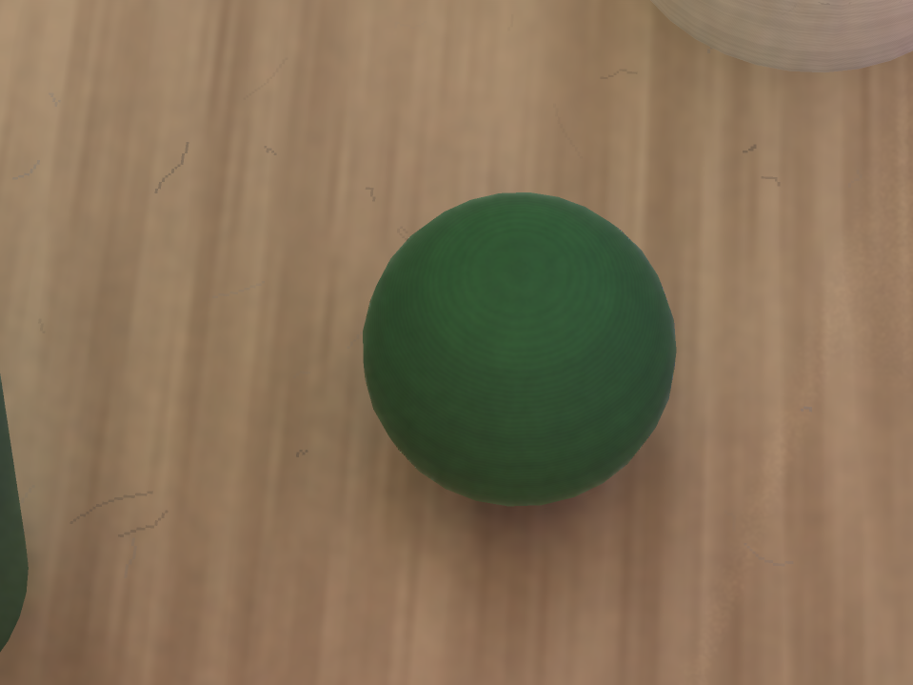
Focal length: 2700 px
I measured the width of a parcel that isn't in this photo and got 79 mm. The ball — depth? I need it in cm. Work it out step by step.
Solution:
Actual size ≈ 4.6 cm
Edges: (363, 349), (675, 349)
Apparent size = 675 - 363 = 312 px
Distance from the camera = focal length · actual size / apparent size = 2700 · 4.6 / 312 = 39.8 cm
